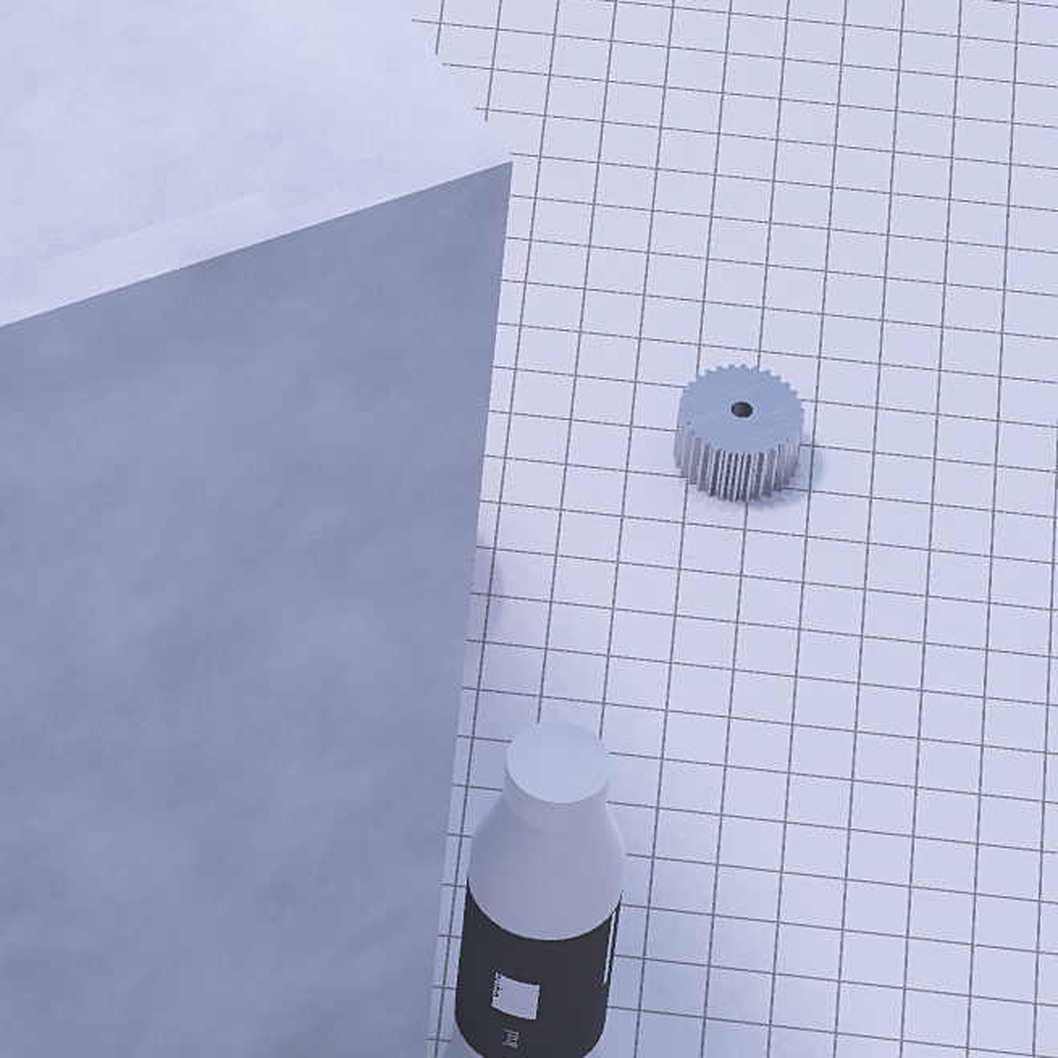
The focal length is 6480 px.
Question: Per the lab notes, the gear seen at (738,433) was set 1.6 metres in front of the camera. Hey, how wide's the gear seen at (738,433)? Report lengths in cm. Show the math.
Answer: Depth = 160.0 cm (from the question)
Endpoints: (677, 424), (800, 442)
Span in pixels = √((800 - 677)² + (442 - 424)²) = 124 px
Real span = depth · span in pixels / focal length = 160.0 · 124 / 6480 = 3.1 cm
